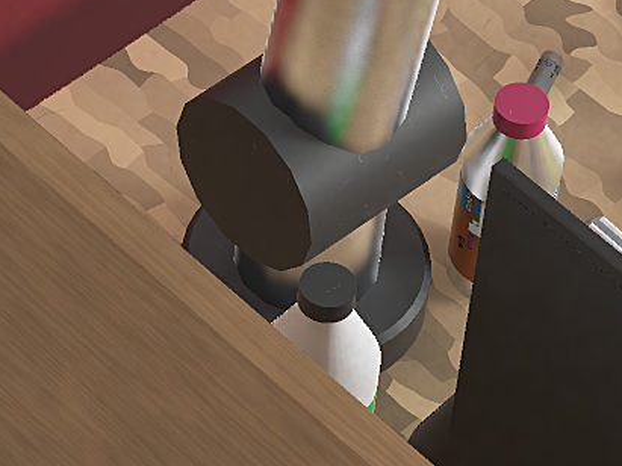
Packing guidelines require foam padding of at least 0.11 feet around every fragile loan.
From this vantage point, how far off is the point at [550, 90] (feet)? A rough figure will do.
10 feet

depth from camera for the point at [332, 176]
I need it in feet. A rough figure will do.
9 feet

